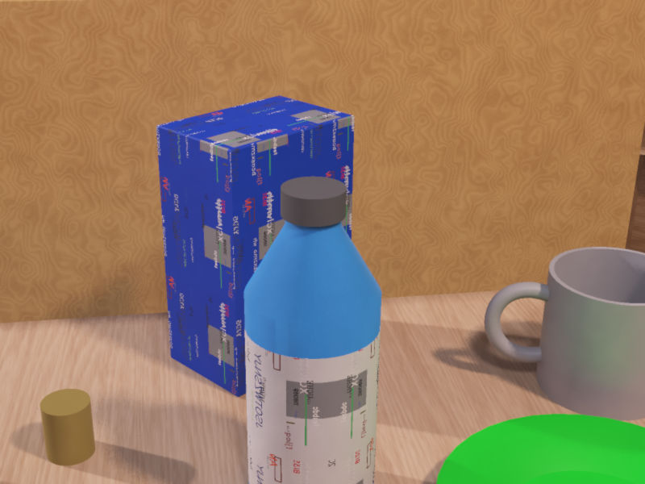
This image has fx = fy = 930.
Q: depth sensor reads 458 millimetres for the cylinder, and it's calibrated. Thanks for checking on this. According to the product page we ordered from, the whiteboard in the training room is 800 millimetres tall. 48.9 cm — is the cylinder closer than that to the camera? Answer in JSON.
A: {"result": true}
